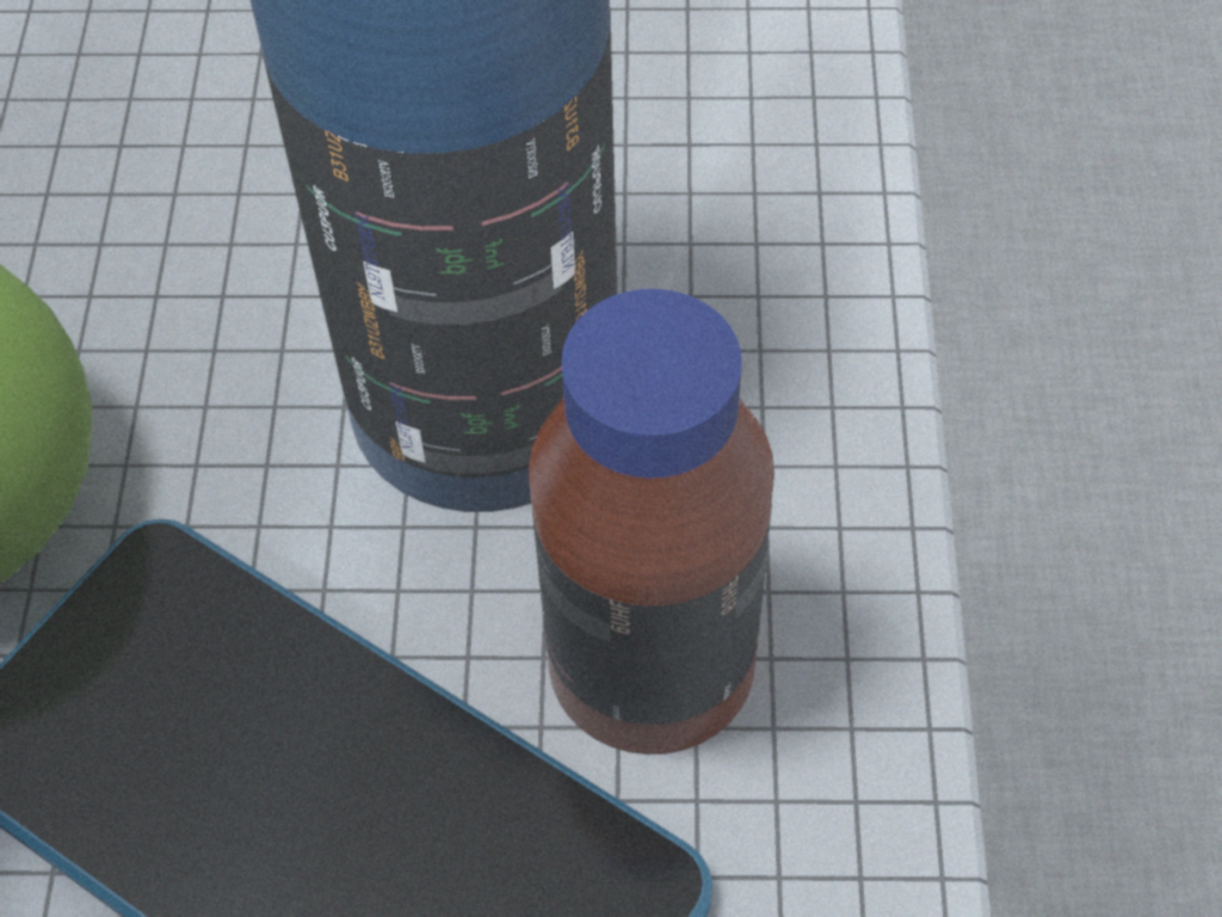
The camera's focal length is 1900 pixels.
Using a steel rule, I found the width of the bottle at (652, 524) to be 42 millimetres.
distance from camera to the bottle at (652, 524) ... 323 millimetres.
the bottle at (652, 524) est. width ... 42 millimetres.
